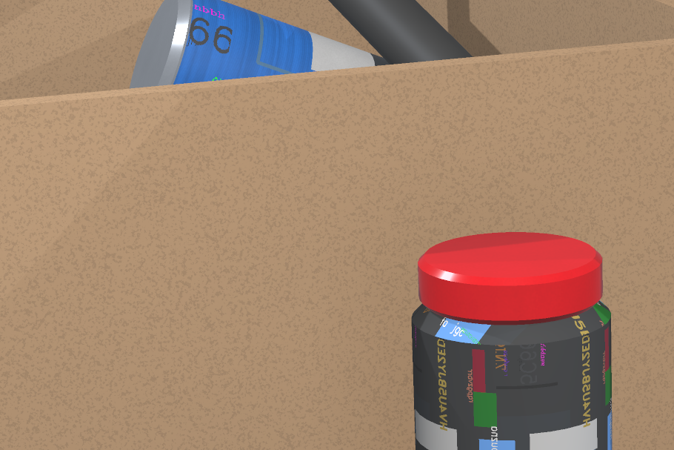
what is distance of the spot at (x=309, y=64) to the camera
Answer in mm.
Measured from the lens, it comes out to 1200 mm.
1200 mm
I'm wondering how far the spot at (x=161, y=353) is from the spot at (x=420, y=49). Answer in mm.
218 mm
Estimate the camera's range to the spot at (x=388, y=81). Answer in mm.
919 mm
